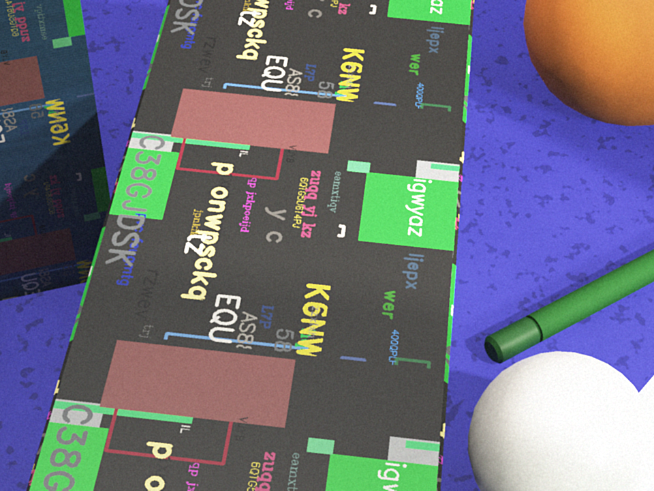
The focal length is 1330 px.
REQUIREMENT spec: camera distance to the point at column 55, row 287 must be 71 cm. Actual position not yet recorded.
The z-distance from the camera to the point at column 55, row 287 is 35.6 cm.
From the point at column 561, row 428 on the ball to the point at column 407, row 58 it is 9.1 cm.
